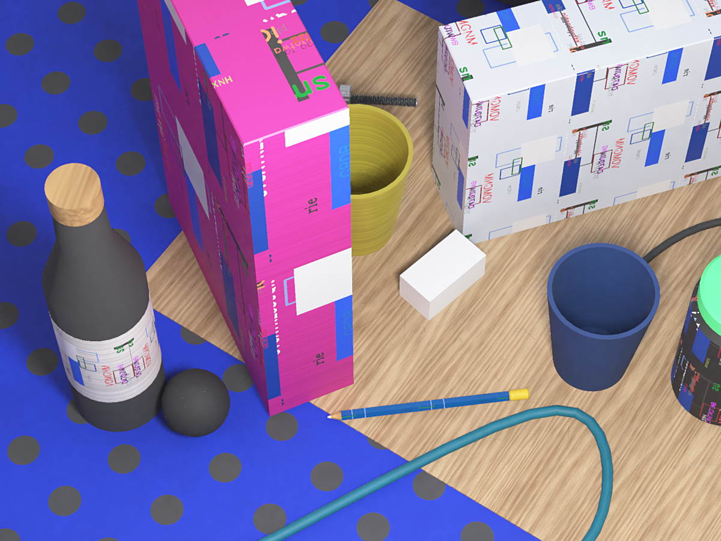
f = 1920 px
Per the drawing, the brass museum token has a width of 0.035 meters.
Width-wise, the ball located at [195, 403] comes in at 0.042 meters.
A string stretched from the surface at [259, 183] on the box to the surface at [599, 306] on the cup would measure 0.314 meters.
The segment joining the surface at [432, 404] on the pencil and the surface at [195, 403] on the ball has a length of 0.151 meters.
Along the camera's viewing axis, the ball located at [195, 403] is 1.18 meters out.
